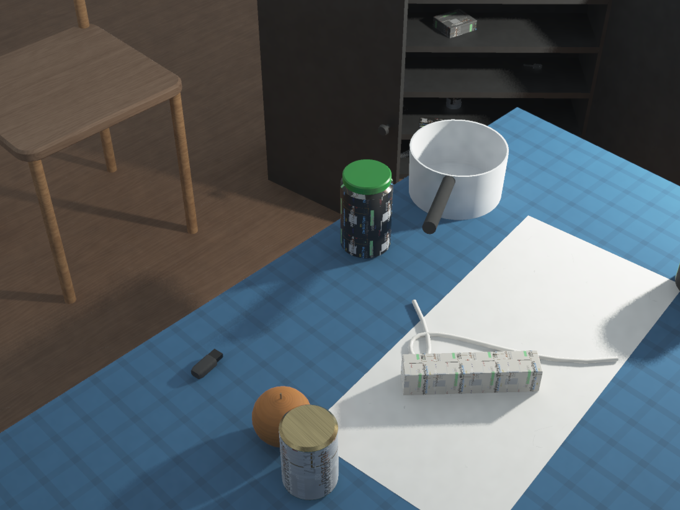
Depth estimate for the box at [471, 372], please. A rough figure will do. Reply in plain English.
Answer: It's about 136 cm away.
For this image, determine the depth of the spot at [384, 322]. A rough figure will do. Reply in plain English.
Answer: Maybe 149 cm.
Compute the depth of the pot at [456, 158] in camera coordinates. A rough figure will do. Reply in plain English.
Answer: The depth is 178 cm.
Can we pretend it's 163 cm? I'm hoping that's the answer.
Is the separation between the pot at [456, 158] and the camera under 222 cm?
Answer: yes
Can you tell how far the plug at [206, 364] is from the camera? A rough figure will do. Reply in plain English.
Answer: That's 140 cm.
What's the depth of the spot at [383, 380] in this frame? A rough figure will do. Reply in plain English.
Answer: 140 cm from the camera.
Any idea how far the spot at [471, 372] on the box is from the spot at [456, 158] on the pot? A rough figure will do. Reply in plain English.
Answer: About 55 cm.
